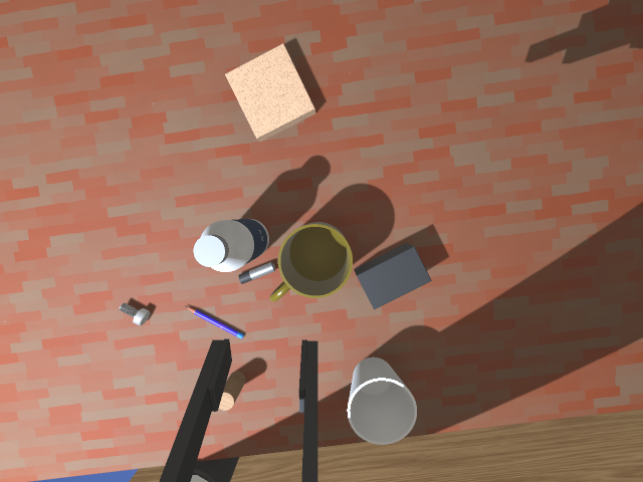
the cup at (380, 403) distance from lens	49 centimetres
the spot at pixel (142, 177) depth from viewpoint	49 centimetres
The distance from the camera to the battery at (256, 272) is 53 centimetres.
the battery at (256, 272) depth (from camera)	53 centimetres
